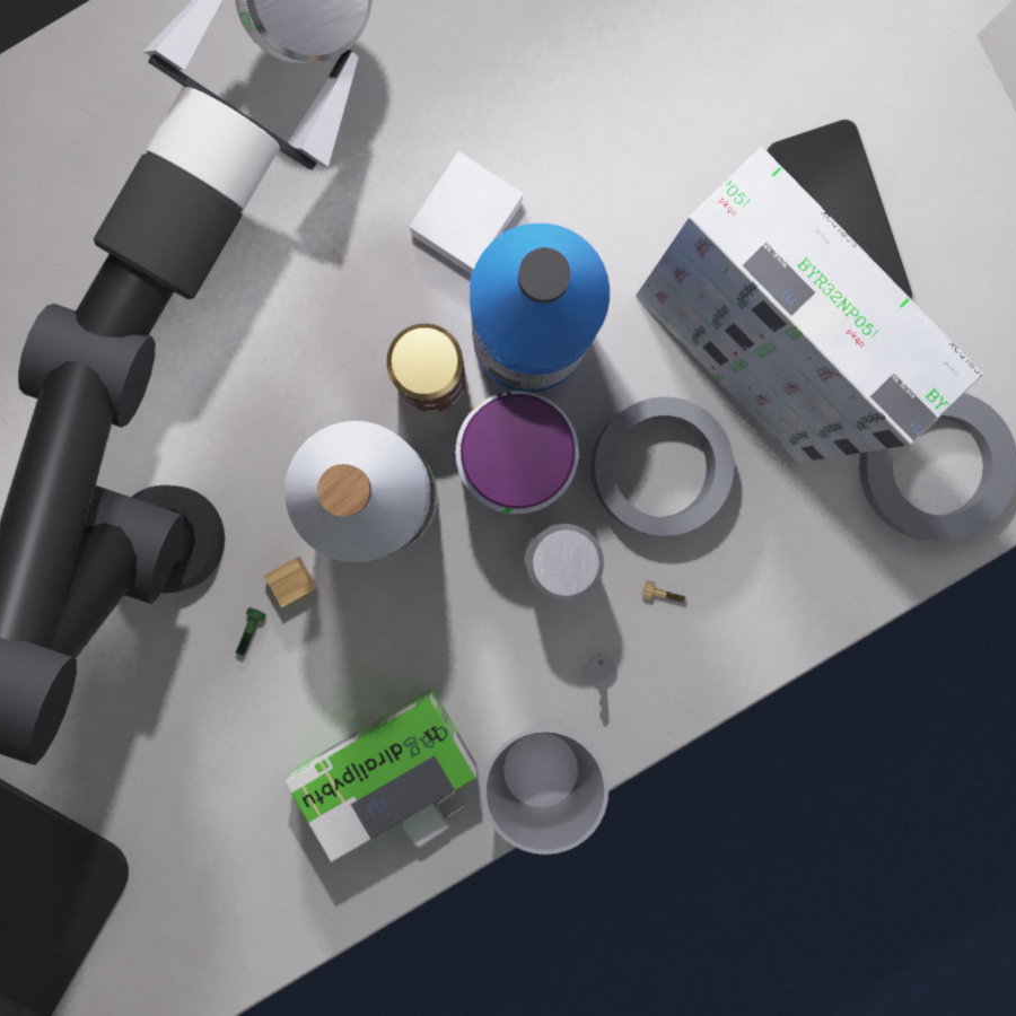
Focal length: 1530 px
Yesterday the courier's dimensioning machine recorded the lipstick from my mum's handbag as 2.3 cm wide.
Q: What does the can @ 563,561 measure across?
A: 5.5 cm
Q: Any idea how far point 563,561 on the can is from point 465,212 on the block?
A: 28.6 cm
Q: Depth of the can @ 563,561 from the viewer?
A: 104.8 cm
